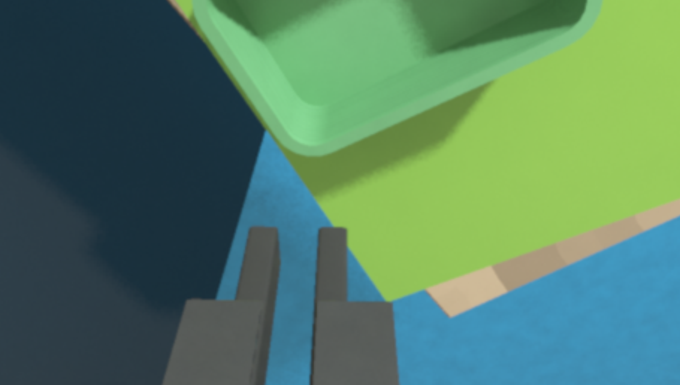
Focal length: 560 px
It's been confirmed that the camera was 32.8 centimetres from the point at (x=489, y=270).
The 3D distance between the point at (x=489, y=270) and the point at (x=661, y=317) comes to 138.5 centimetres.
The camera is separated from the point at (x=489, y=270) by 32.8 centimetres.
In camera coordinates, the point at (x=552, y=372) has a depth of 160.6 centimetres.
